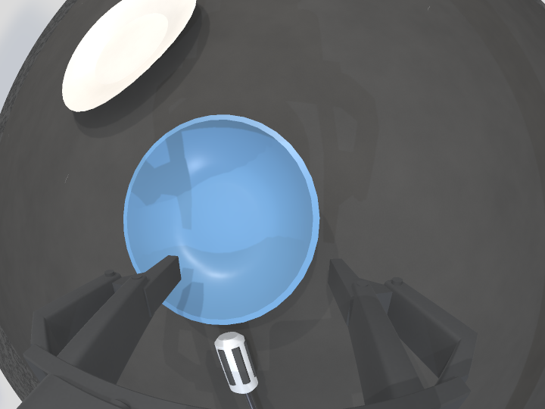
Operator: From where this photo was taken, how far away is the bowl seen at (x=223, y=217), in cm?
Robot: 13.6
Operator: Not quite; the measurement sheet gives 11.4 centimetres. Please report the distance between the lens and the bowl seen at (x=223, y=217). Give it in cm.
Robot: 11.4
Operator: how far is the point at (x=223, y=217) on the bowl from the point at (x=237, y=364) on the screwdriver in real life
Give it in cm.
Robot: 7.4
